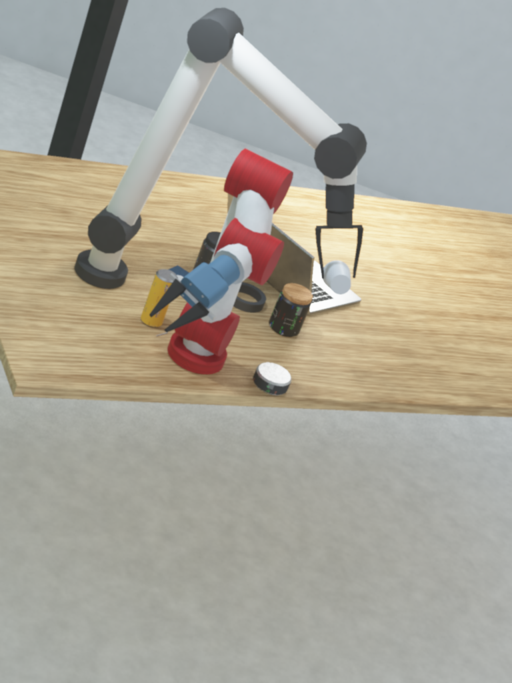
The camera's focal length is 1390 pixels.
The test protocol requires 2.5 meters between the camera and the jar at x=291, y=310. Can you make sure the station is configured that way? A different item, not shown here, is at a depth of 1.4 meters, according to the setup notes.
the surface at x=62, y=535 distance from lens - 3.8 meters.
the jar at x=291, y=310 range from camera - 3.4 meters.
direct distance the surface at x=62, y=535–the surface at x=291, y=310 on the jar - 1 meter.
